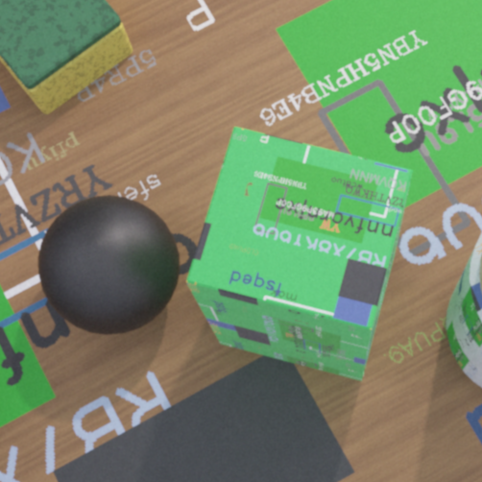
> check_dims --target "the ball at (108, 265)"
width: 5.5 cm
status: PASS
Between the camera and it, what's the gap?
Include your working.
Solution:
Physical size ≈ 5.5 cm, as given
Edge pixels: (59, 314), (158, 215)
Size in the image = sqrt((158 - 59)^2 + (314 - 215)^2) = 140 px
Focal length ≈ 1010 px
Distance = focal length * physical size / size in the image = 1010 * 5.5 / 140 = 39.7 cm
